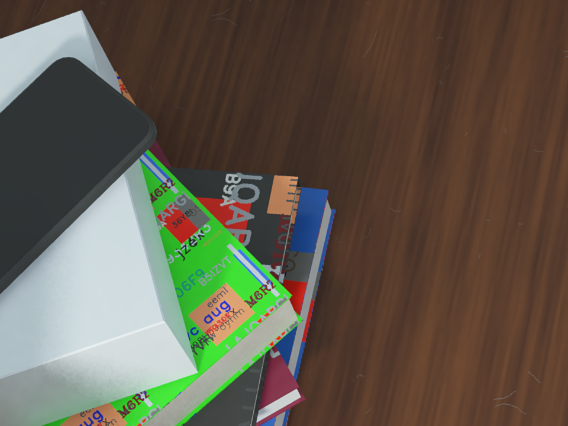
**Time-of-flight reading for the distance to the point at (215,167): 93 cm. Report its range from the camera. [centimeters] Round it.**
93 cm.

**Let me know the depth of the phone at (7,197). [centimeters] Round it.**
76 cm.

